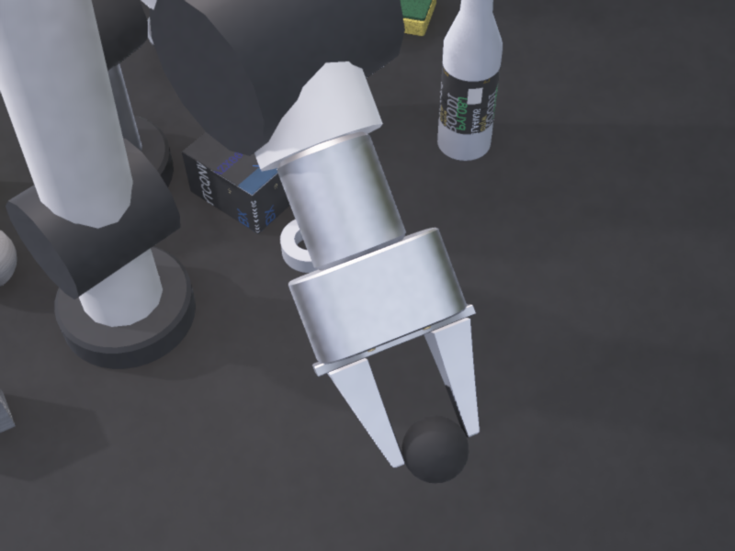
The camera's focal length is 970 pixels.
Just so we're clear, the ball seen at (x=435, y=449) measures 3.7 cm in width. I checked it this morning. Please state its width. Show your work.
Real size ≈ 3.7 cm (given)
Answer: 3.7 cm
